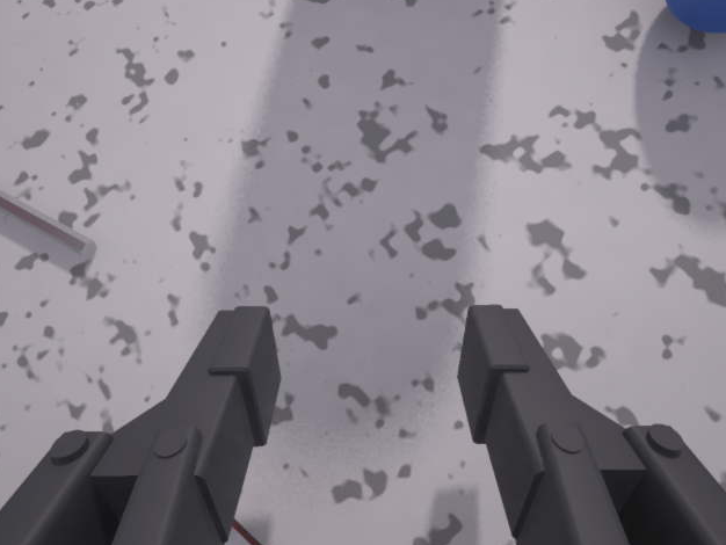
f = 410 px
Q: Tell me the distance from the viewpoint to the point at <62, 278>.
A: 0.141 m
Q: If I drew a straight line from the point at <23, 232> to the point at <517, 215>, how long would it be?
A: 0.17 m
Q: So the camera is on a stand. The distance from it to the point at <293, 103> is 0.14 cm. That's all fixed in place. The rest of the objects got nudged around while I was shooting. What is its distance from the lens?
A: Roughly 0.143 m. The 0.14 cm figure must have the wrong number or unit.
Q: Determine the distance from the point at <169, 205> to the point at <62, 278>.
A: 0.044 m
